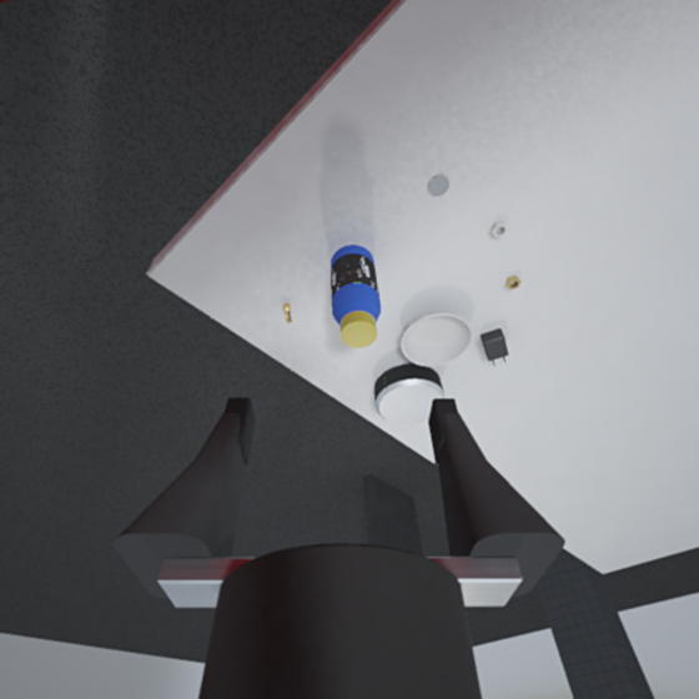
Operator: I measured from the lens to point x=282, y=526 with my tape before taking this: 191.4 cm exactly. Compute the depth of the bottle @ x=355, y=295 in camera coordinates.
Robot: 29.5 cm
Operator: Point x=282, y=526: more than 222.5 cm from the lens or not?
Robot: nope
